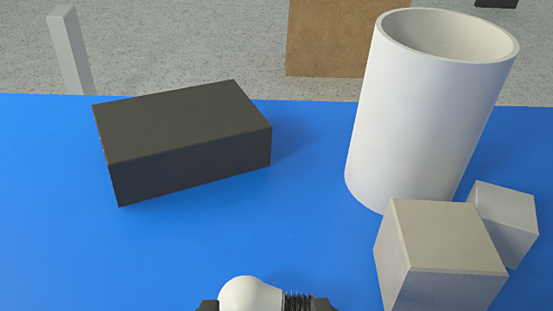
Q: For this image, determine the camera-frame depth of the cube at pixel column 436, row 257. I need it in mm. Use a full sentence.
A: The cube at pixel column 436, row 257 is at a depth of 197 mm.
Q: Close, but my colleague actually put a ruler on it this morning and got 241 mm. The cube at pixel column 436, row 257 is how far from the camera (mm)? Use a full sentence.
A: The distance between the lens and the cube at pixel column 436, row 257 is 241 mm.
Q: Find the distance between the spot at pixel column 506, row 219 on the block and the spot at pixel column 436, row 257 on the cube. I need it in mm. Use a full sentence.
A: The 3D distance between the spot at pixel column 506, row 219 on the block and the spot at pixel column 436, row 257 on the cube comes to 85 mm.
